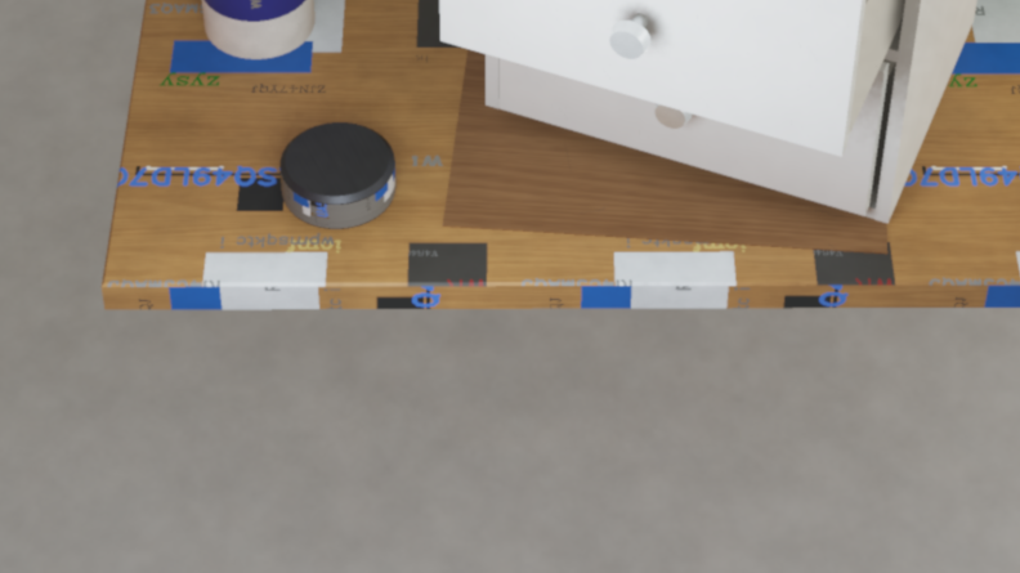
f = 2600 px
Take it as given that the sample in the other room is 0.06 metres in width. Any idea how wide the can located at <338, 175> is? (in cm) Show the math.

Distance: about 191.7 cm
Edges: (281, 175), (394, 175)
Size in the image = 394 - 281 = 113 px
Physical size = distance * size in the image / focal length = 191.7 * 113 / 2600 = 8.3 cm
